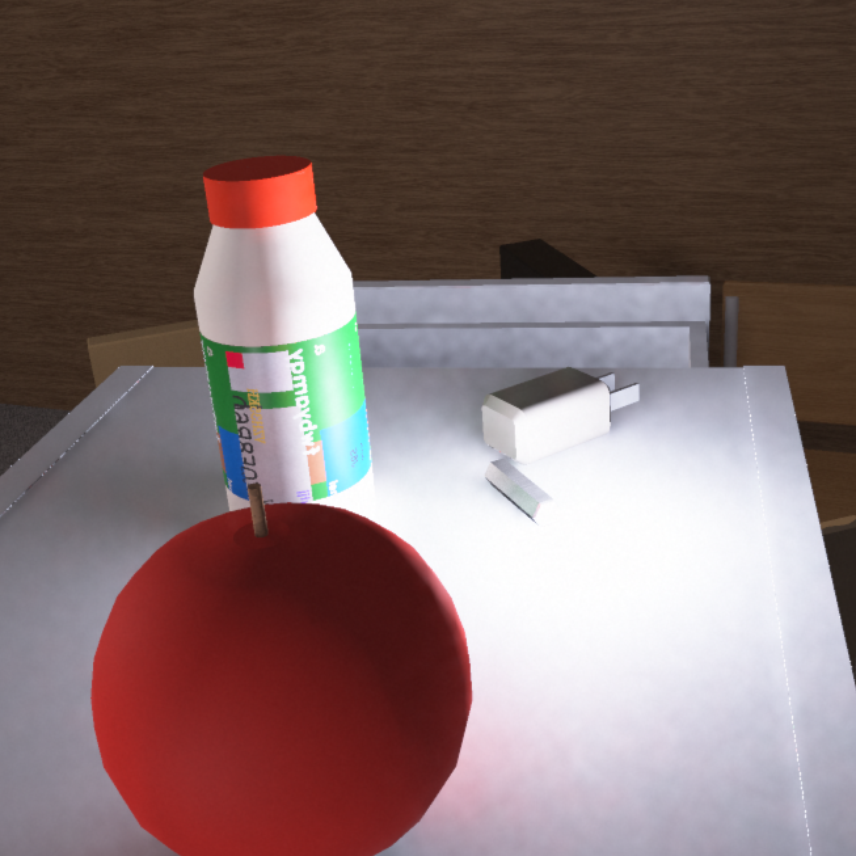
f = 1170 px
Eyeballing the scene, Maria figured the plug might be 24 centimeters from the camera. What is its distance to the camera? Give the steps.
Physical span ≈ 2.6 cm
Edge pixels: (548, 374), (573, 446)
Span in the image = √((573 − 548)² + (446 − 374)²) = 76 px
Distance = focal length × physical span ÷ span in the image = 1170 × 2.6 ÷ 76 = 40.0 cm
